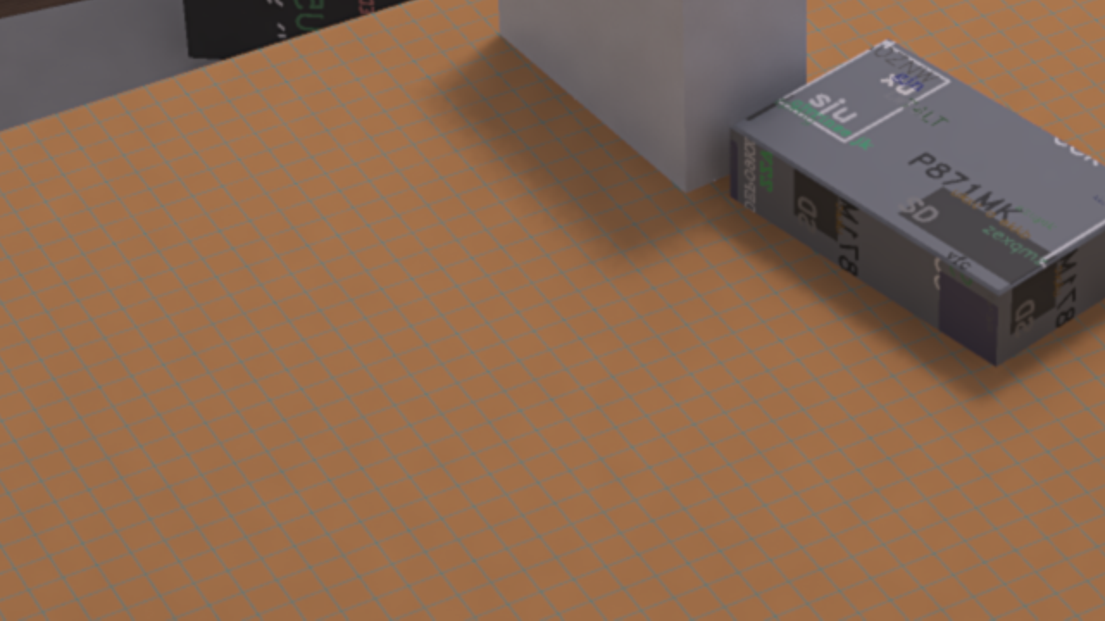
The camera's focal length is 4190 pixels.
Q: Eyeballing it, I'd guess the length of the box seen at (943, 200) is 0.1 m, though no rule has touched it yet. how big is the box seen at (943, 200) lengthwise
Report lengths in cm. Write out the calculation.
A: Depth: about 105.4 cm
Endpoints: (783, 98), (1102, 297)
Apparent span = sqrt((1102 - 783)^2 + (297 - 98)^2) = 376 px
Physical span = depth * apparent span / focal length = 105.4 * 376 / 4190 = 9.5 cm
